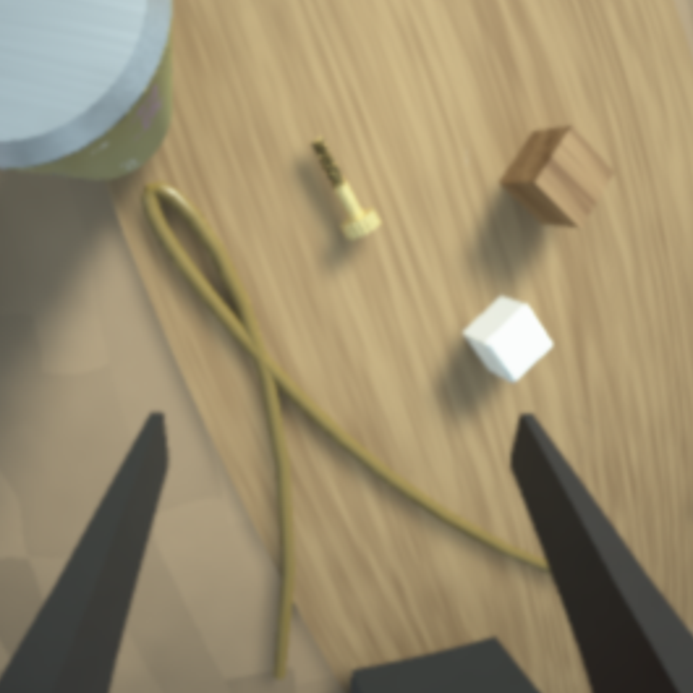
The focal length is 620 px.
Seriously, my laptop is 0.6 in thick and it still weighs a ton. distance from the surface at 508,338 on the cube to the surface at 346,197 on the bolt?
Around 3.3 in.

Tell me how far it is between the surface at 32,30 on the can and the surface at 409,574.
Around 10.7 in.

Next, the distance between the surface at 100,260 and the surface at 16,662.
Around 6.7 in.

